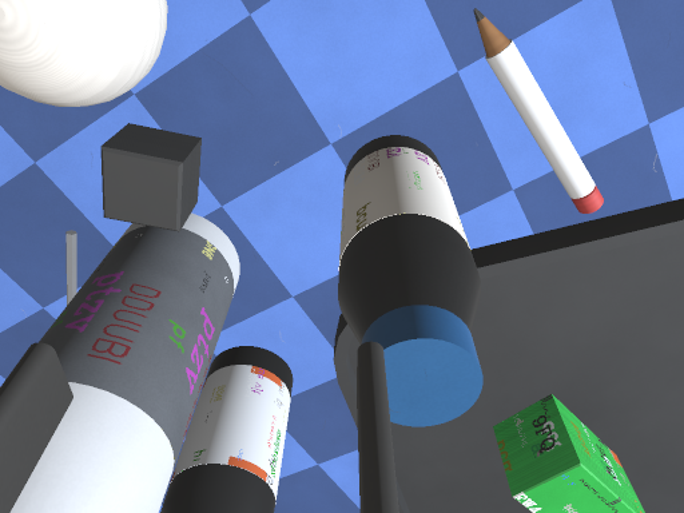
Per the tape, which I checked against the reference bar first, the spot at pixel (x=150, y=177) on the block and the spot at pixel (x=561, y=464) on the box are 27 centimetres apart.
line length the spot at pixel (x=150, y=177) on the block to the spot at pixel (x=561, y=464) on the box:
27 centimetres
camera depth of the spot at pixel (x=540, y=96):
23.5 centimetres
